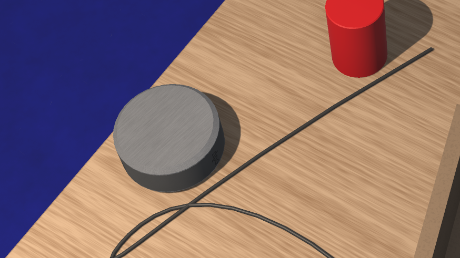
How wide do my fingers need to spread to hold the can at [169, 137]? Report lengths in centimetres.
8.3
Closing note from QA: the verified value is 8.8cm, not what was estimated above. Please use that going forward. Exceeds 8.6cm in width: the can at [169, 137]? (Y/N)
Y
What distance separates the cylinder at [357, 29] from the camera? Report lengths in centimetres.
94.7
